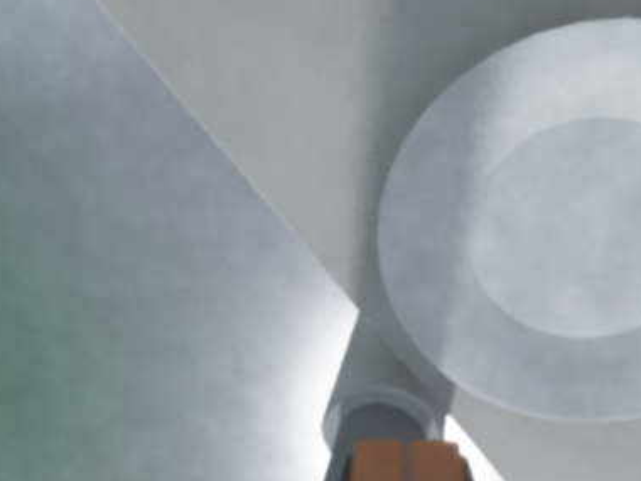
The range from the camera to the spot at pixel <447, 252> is 0.39 m.
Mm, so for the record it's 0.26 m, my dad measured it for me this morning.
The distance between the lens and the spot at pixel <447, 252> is 0.26 m.
